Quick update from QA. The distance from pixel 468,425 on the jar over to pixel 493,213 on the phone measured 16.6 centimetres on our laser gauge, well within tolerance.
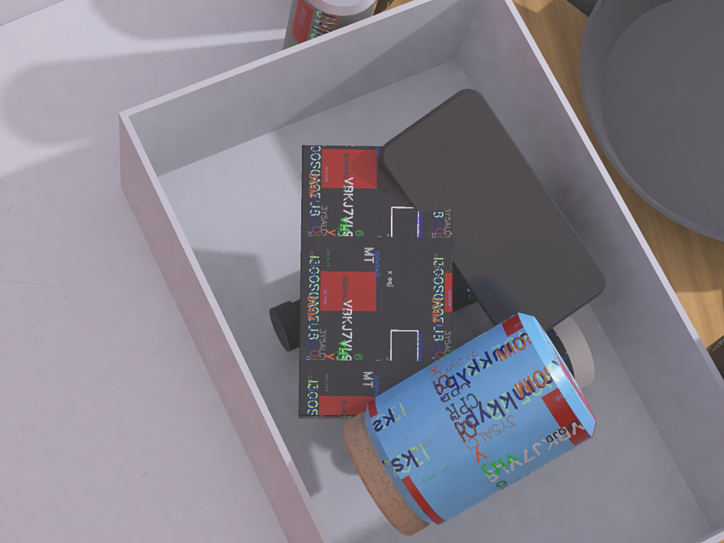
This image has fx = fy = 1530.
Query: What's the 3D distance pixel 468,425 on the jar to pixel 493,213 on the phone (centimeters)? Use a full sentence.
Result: As the crow flies, pixel 468,425 on the jar to pixel 493,213 on the phone is 16.6 centimetres.
